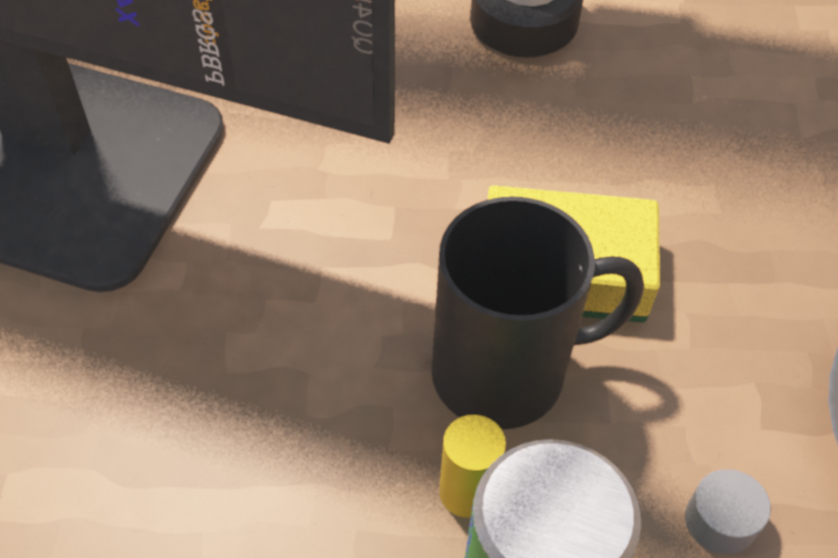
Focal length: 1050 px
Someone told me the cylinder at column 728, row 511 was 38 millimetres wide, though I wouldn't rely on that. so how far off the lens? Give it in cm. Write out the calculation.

Real size ≈ 3.8 cm
Edge pixels: (695, 490), (759, 533)
Size in pixels = √((759 − 695)² + (533 − 490)²) = 77 px
Depth = focal length × real size / size in pixels = 1050 × 3.8 / 77 = 51.8 cm
